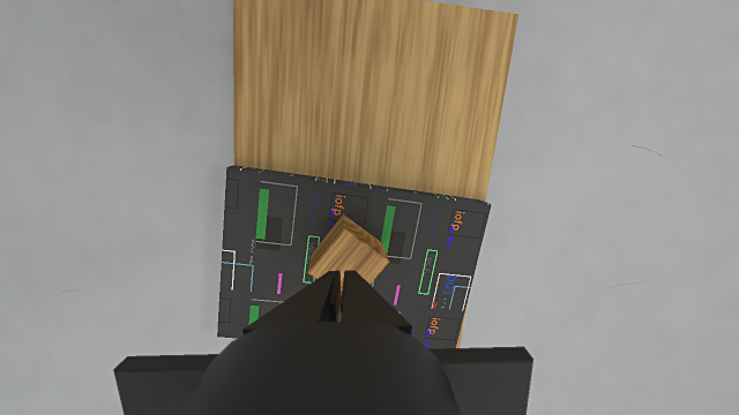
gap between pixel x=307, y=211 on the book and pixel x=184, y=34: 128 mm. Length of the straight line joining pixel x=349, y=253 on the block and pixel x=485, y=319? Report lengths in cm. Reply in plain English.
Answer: It comes to 14.6 centimeters.
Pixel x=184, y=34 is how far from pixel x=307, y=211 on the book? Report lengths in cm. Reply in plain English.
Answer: The stated value is 12.8 centimeters.
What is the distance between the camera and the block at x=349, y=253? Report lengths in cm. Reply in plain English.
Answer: 17.4 centimeters.
